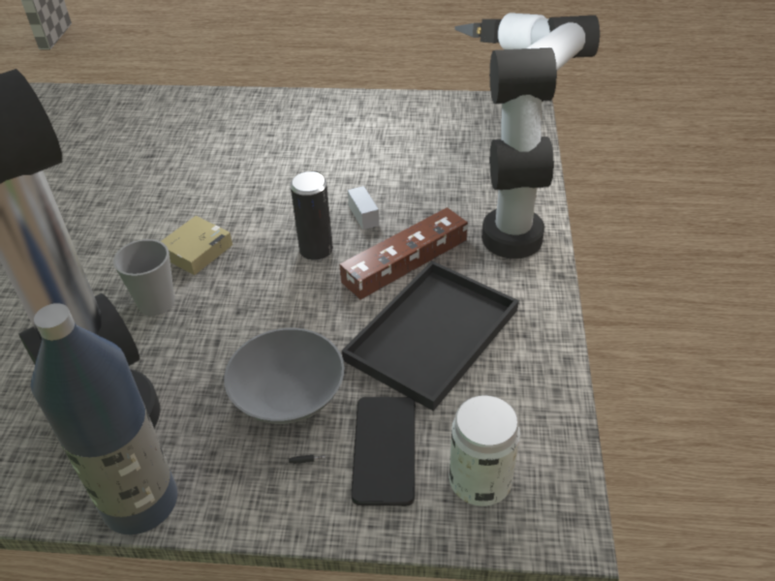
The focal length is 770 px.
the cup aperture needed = 2.7 in
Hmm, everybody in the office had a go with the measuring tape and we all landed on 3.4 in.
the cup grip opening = 3.4 in
